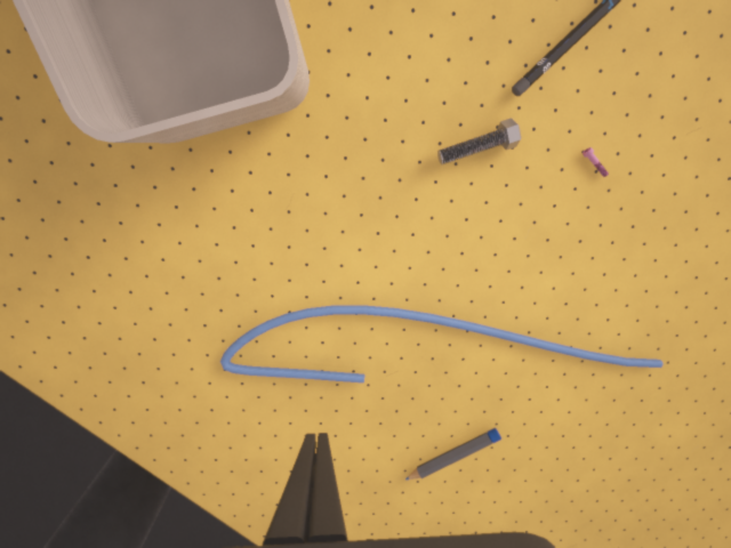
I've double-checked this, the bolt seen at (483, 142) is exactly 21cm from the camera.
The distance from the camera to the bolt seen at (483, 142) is 21cm.
